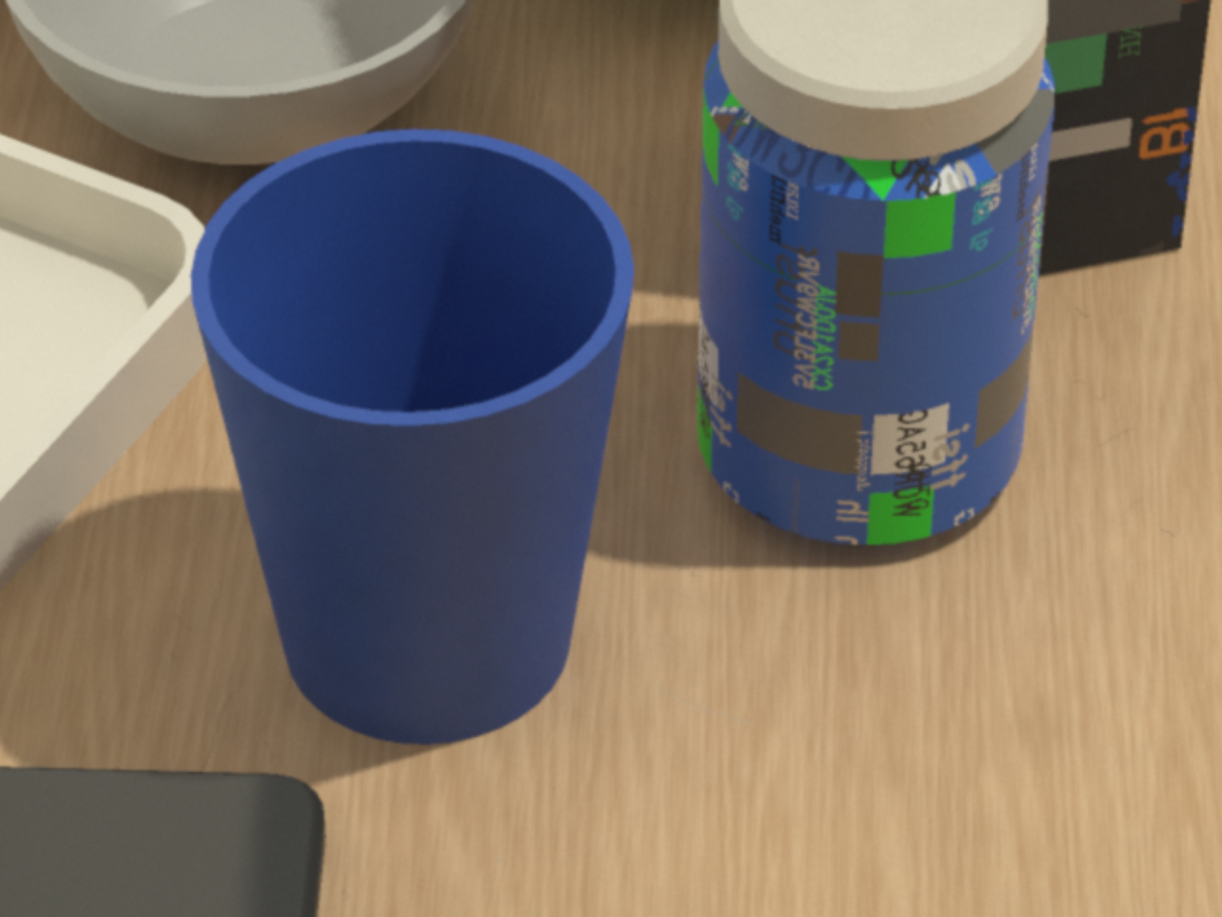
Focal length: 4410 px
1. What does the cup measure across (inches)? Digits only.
2.6
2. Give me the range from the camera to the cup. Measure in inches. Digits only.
28.4
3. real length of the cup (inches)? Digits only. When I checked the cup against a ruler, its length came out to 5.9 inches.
5.9
